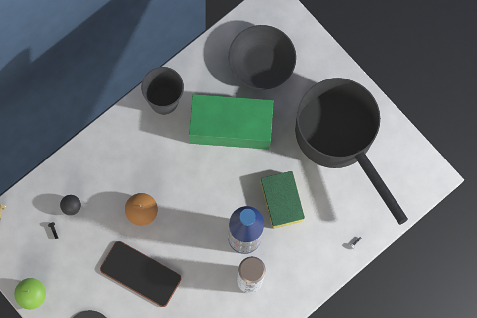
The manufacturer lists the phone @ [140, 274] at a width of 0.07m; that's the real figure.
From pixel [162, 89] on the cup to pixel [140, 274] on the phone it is 0.38m.
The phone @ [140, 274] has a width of 0.07m.
